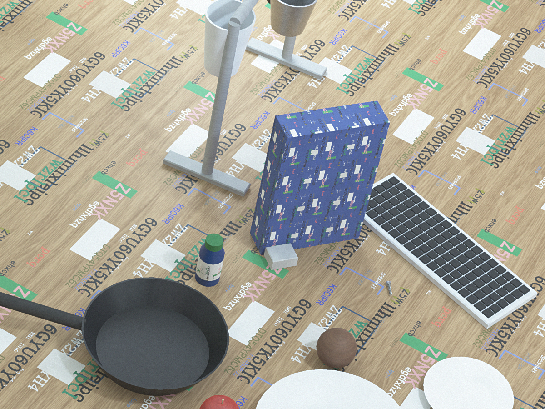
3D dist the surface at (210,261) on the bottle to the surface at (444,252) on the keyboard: 0.44 meters
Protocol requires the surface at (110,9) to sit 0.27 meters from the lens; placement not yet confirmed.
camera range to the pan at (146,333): 3.22 meters
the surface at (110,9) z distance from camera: 3.8 meters
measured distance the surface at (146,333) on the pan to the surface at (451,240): 0.6 meters
